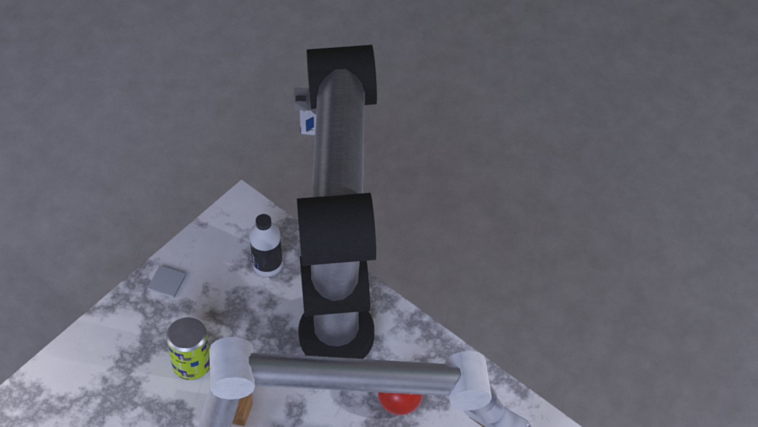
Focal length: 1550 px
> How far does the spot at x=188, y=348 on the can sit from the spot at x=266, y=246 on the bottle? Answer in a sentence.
Between the spot at x=266, y=246 on the bottle and the spot at x=188, y=348 on the can, the distance is 0.27 m.
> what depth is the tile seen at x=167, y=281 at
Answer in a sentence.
Along the camera's viewing axis, the tile seen at x=167, y=281 is 3.02 m out.
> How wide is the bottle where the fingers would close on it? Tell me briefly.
Width-wise, the bottle comes in at 0.06 m.
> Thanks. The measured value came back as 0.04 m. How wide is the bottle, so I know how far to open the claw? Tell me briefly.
The width of the bottle is 0.04 m.
